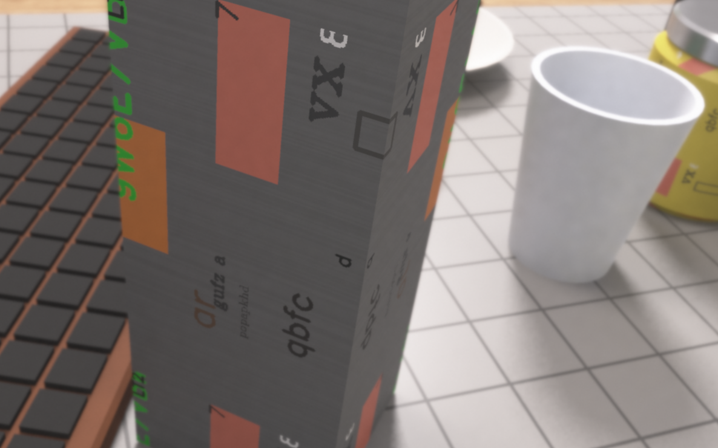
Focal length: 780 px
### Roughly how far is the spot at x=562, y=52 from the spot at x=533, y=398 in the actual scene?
approx. 157 millimeters

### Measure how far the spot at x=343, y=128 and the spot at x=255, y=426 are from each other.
approx. 109 millimeters

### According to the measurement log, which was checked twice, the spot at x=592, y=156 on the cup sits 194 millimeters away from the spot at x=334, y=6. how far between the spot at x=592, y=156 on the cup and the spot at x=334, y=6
194 millimeters

